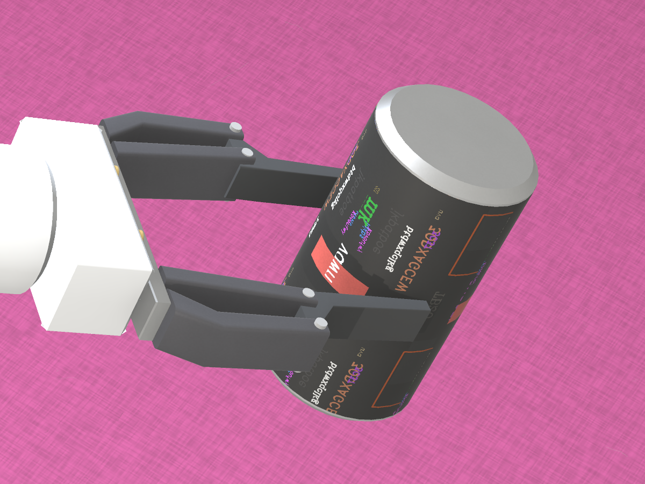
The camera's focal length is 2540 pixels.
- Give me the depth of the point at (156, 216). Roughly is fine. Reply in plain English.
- The distance from the camera to the point at (156, 216) is 232 cm.
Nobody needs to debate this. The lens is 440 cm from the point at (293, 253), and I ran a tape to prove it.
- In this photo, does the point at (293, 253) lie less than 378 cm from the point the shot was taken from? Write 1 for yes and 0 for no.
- 0
